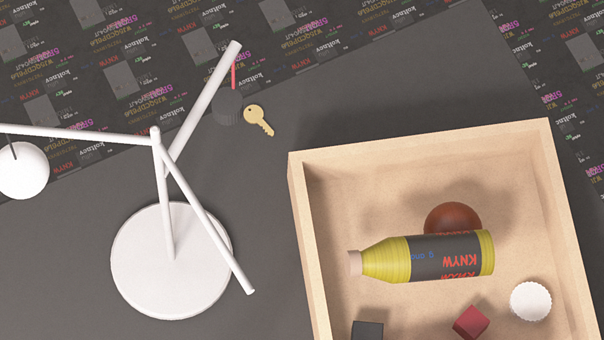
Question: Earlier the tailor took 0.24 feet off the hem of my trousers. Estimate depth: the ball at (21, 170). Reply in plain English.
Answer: Roughly 5.1 feet.

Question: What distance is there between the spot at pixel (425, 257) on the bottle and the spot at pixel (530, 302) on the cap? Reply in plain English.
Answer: Roughly 0.5 feet in a straight line.

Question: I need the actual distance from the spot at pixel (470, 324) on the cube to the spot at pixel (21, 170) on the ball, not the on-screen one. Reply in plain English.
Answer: It's about 1.8 feet.

